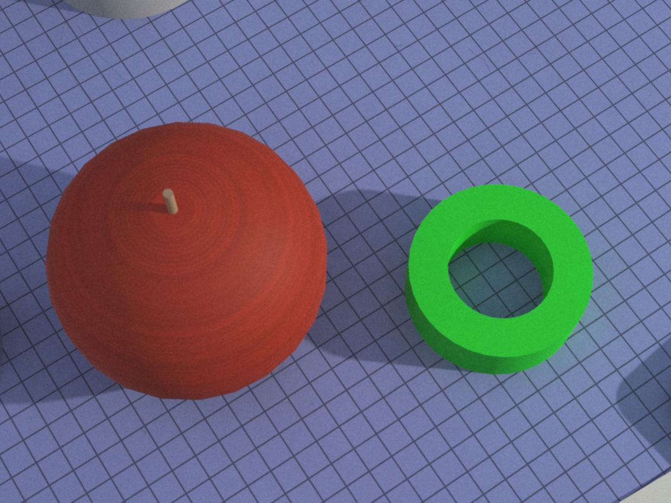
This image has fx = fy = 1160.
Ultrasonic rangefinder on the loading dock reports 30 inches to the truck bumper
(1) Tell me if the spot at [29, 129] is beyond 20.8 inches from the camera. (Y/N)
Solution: N.
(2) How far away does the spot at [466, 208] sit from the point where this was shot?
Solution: 14.1 inches.
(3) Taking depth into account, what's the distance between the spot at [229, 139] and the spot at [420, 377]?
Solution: 3.8 inches.
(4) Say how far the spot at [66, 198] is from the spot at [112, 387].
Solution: 2.8 inches.
